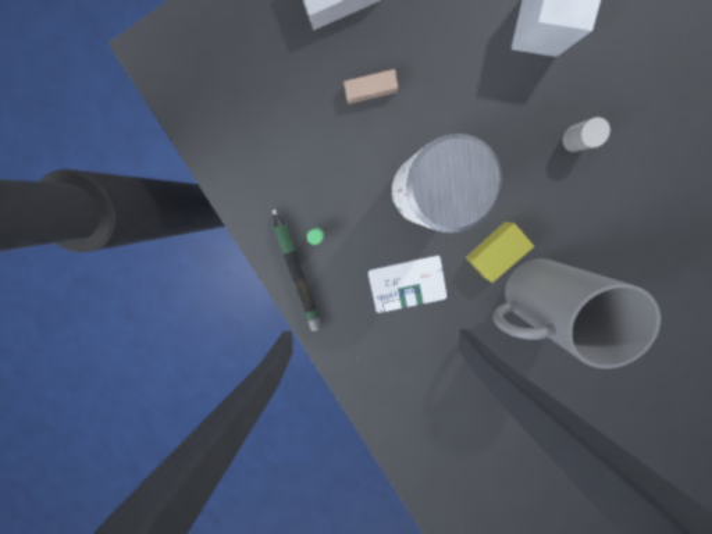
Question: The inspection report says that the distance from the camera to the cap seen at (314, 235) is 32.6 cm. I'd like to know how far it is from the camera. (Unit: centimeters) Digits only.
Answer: 32.6

